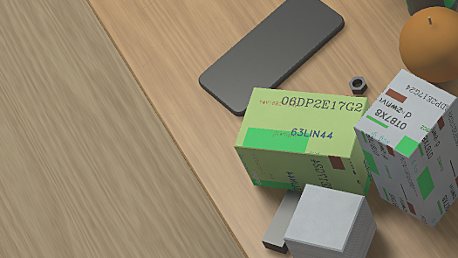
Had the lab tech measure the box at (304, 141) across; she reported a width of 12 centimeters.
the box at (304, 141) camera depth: 137 centimeters.
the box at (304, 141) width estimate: 12 centimeters.
